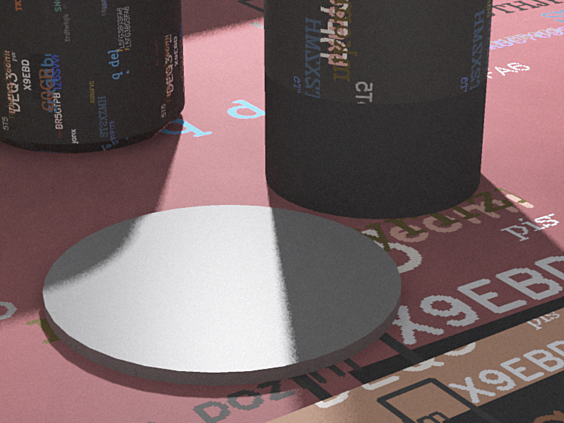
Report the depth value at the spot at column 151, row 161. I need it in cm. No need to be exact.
46 centimetres.

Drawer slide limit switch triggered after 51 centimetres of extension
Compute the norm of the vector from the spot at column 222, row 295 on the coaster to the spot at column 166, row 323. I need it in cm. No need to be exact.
2 centimetres.

